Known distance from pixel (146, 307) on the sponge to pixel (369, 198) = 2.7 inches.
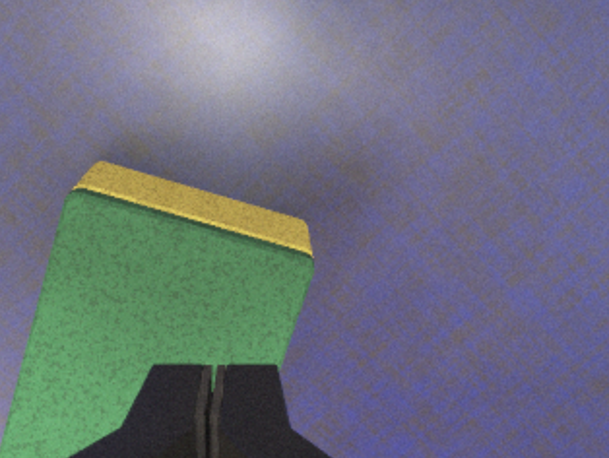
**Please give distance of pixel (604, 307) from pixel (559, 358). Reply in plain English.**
The straight-line distance between pixel (604, 307) and pixel (559, 358) is 0.8 inches.

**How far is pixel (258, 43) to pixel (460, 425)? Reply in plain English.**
In the real scene, pixel (258, 43) and pixel (460, 425) are separated by 5.2 inches, point to point.

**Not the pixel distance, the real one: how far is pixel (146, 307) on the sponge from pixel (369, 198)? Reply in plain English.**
The 3D distance between pixel (146, 307) on the sponge and pixel (369, 198) comes to 2.7 inches.

